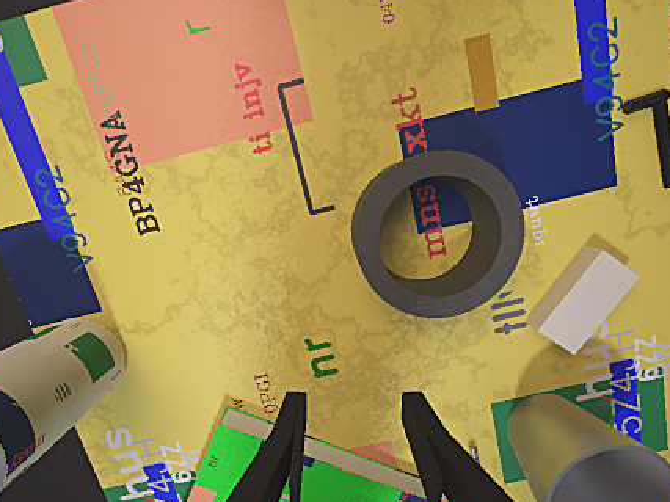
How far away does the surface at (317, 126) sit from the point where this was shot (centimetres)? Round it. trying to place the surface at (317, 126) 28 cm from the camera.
about 27 cm
